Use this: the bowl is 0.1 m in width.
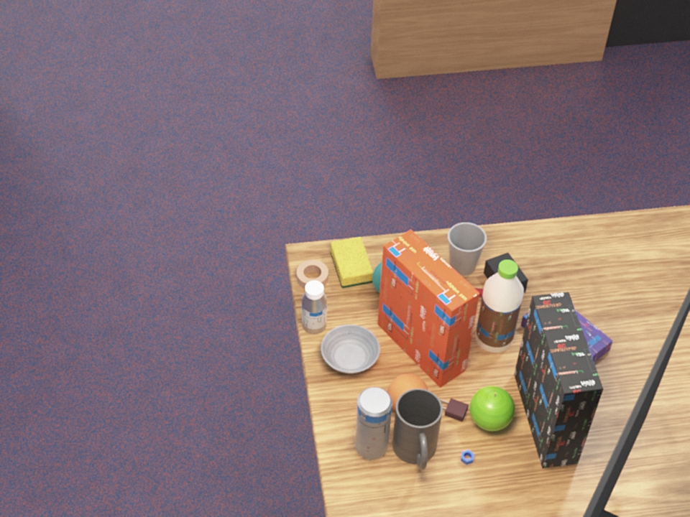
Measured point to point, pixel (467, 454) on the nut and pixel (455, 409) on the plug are 0.08 m apart.
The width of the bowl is 0.1 m.
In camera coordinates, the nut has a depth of 1.9 m.
